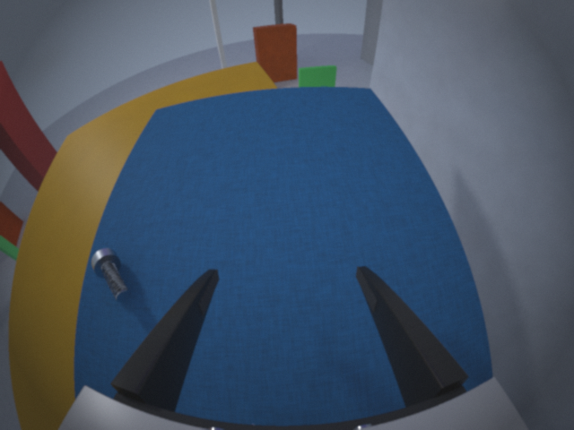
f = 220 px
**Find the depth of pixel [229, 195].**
8.6 inches or so.

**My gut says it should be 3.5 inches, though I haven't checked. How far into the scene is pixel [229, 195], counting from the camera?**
Looks like 8.6 inches.

